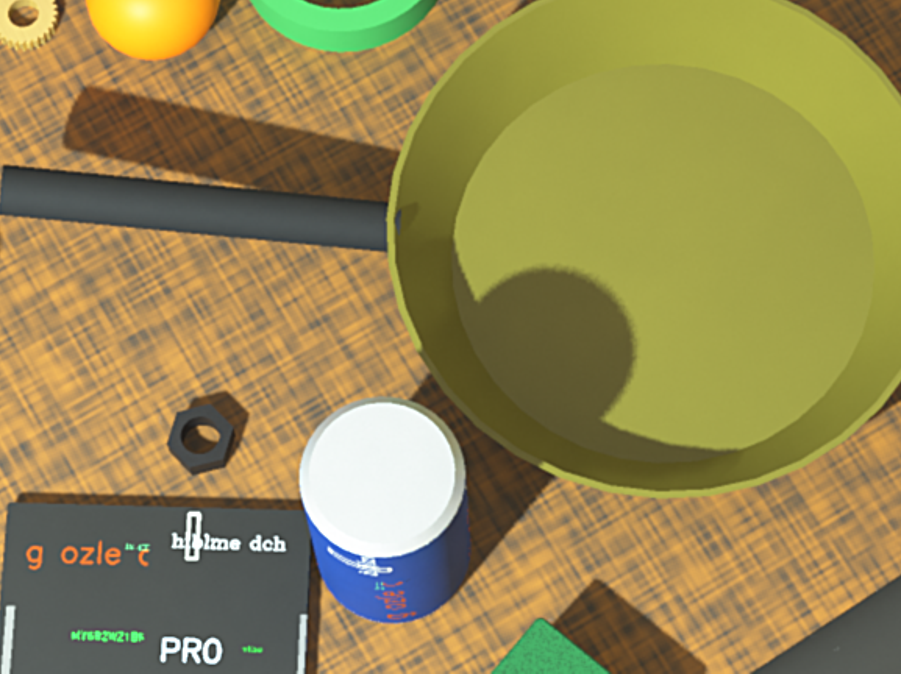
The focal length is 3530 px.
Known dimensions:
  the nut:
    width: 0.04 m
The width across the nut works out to 0.04 m.
